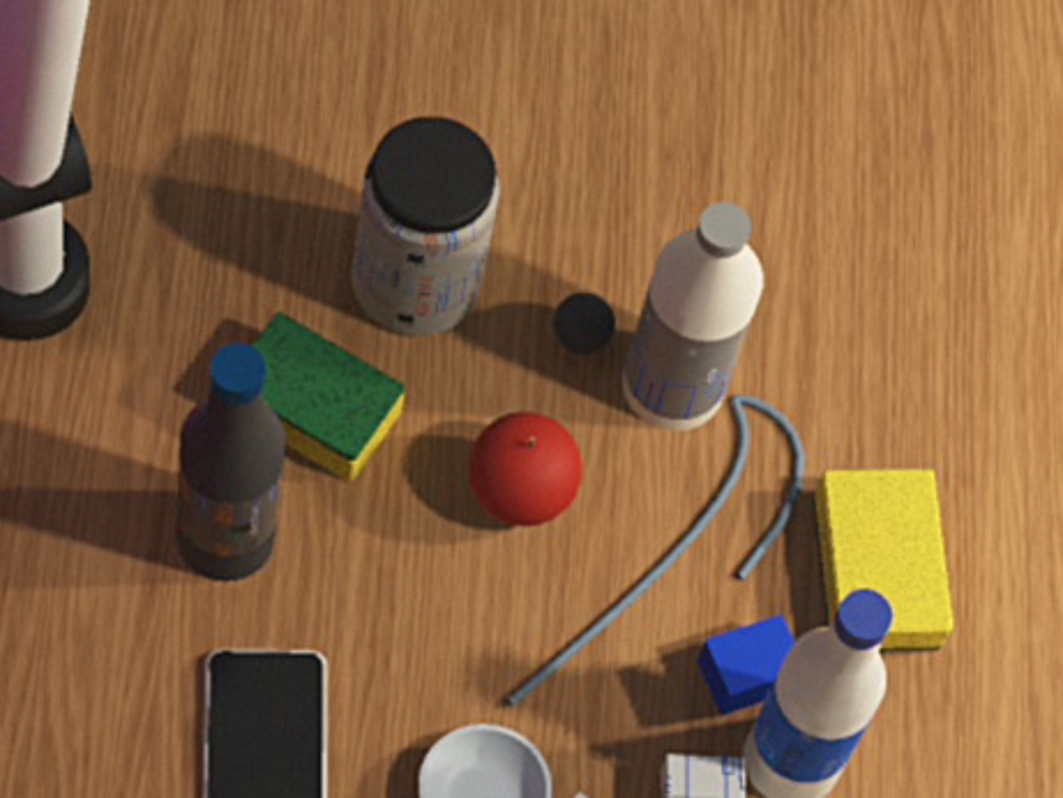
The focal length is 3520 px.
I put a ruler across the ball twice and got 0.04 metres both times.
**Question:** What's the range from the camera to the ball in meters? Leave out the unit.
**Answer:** 2.34

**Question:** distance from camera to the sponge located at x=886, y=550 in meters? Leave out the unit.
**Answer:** 2.31

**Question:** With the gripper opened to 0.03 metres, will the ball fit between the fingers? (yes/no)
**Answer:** No.

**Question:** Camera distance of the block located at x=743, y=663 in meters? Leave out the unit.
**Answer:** 2.26

